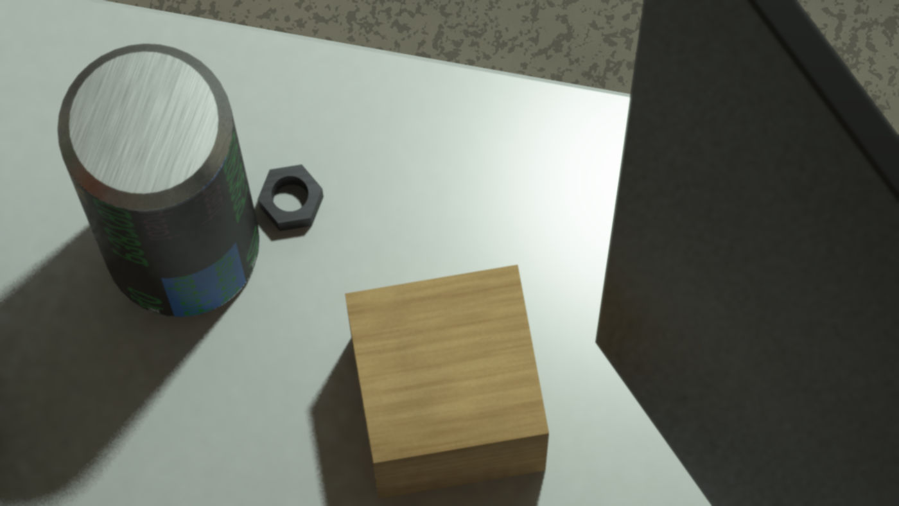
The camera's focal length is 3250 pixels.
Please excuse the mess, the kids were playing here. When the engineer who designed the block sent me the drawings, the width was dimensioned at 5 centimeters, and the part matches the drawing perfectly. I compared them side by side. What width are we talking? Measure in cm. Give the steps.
True span = 5.0 cm (your figure)
There's nothing to calculate: the width is 5.0 cm.
